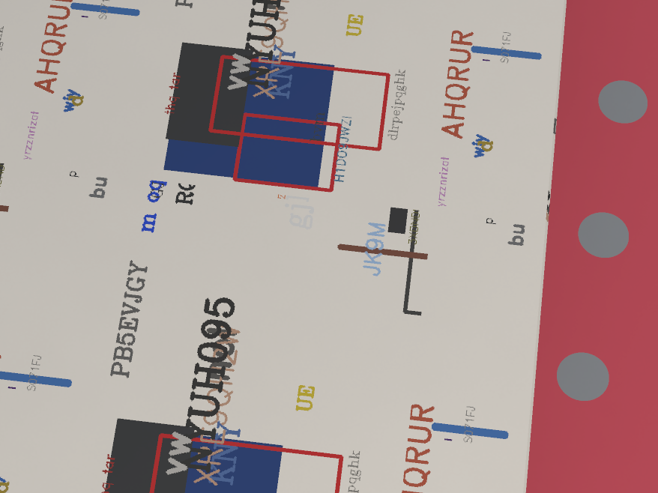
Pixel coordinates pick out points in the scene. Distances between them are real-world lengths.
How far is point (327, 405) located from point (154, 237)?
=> 74 mm.
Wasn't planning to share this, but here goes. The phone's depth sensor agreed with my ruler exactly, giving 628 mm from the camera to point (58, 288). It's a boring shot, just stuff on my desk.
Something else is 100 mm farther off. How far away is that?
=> 728 mm.
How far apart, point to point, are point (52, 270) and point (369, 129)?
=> 105 mm.
